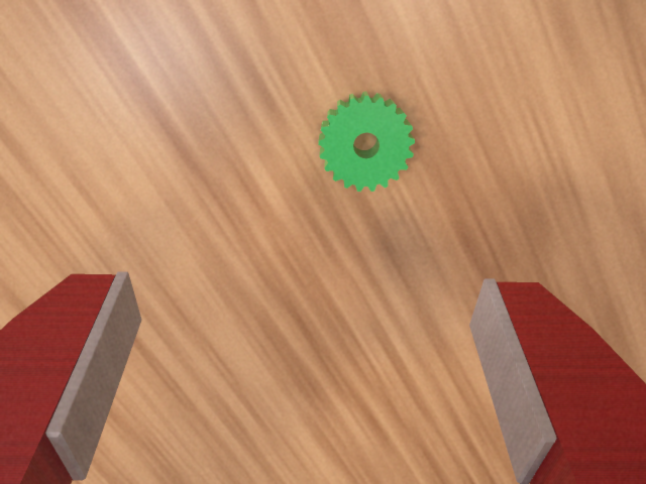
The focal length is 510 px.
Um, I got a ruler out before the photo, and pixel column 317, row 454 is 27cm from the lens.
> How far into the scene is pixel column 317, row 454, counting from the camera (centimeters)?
27cm
